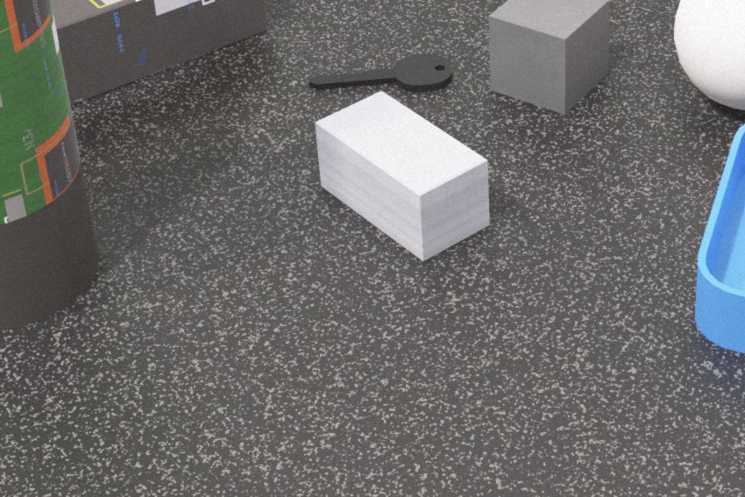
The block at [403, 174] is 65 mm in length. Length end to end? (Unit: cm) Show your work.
Real size = 6.5 cm (given)
Answer: 6.5 cm
